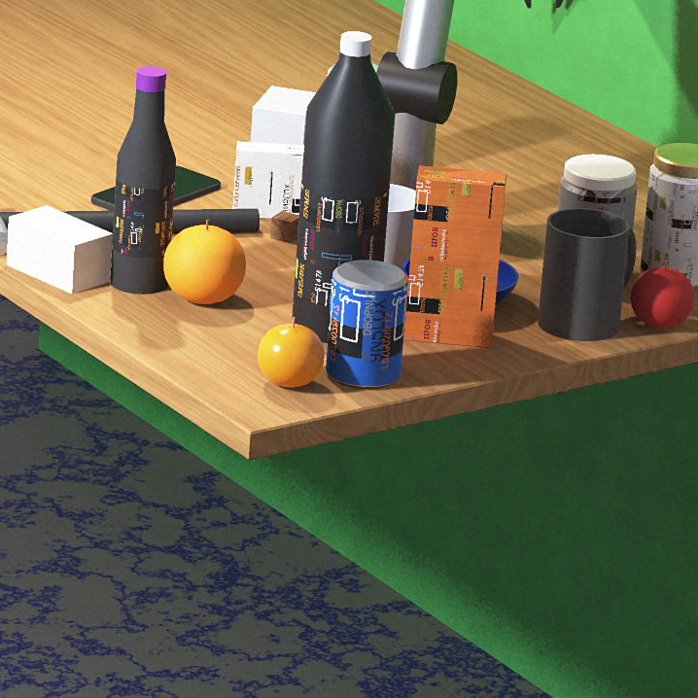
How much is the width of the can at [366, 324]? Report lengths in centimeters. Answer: 7
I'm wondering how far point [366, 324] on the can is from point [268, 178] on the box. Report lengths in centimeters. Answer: 46
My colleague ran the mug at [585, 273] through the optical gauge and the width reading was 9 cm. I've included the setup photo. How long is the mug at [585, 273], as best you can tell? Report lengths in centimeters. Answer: 14
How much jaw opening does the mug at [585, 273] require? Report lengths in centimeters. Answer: 9
